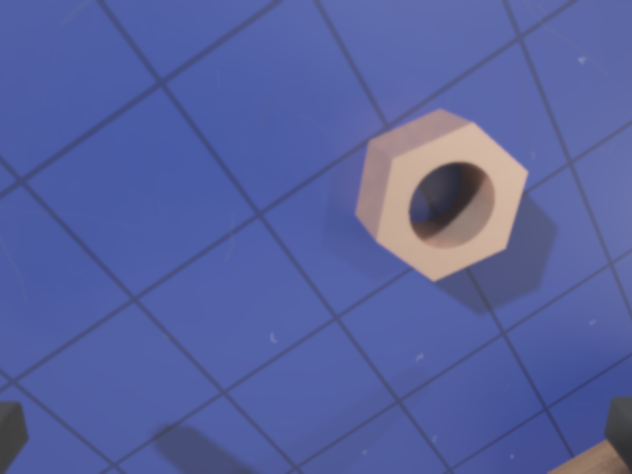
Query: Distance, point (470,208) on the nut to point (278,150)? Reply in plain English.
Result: My estimate is 3.9 cm.
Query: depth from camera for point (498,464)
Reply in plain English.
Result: The camera is 14.7 cm from point (498,464).
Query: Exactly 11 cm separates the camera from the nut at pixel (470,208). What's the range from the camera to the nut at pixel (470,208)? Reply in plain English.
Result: It's 11 cm away.
